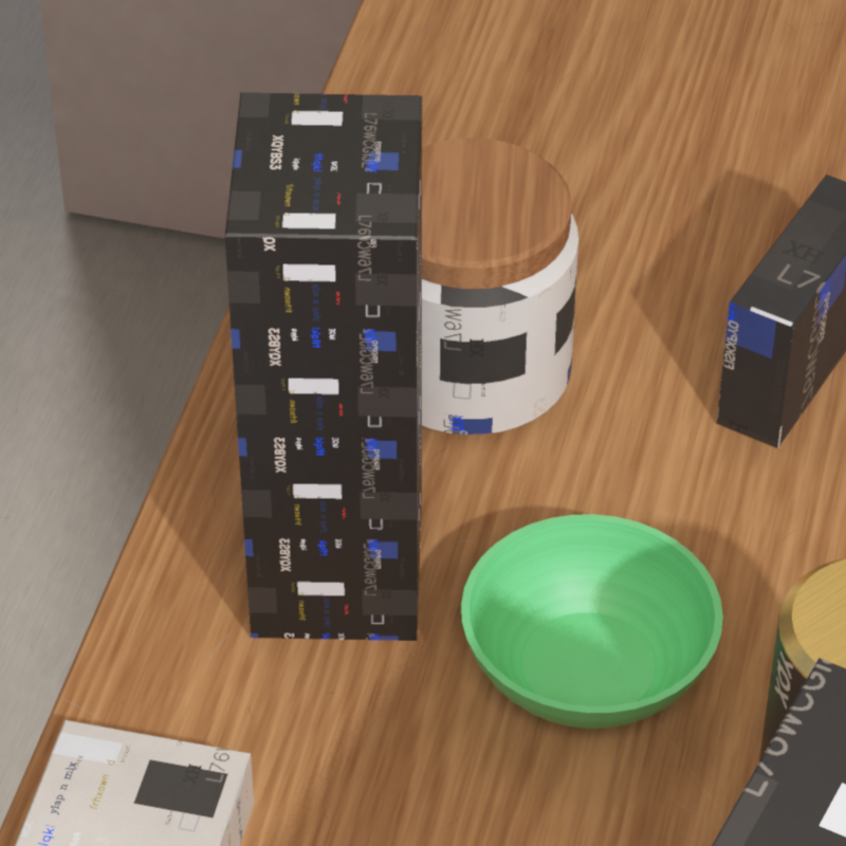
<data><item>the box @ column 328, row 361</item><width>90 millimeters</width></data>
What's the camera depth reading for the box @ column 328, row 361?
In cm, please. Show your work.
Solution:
True size ≈ 9.0 cm (as stated)
Edges: (233, 366), (421, 366)
Size in pixels = 421 − 233 = 188 px
Focal length ≈ 2850 px
Distance = focal length × true size / size in pixels = 2850 × 9.0 / 188 = 136.4 cm
